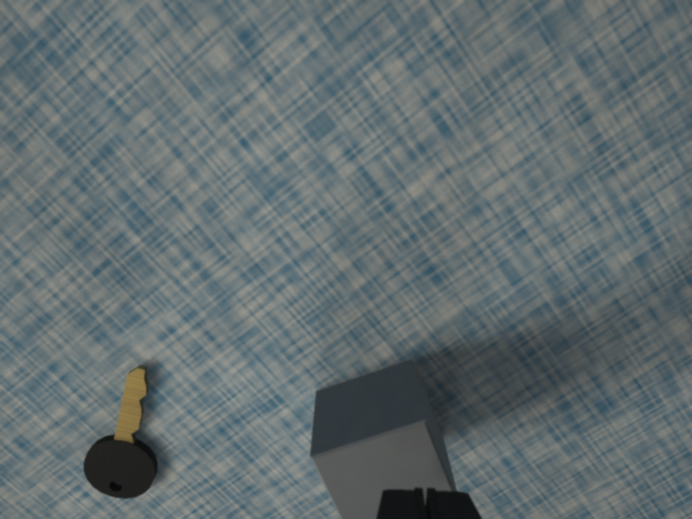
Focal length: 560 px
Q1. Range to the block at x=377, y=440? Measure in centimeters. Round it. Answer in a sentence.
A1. The camera sees the block at x=377, y=440 at a depth of 13 cm.

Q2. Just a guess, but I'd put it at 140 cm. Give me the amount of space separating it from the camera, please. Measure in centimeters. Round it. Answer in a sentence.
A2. Measured from the camera, the block at x=377, y=440 is 13 cm away.

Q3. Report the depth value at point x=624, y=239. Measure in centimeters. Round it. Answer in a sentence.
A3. Point x=624, y=239 is at a depth of 15 cm.

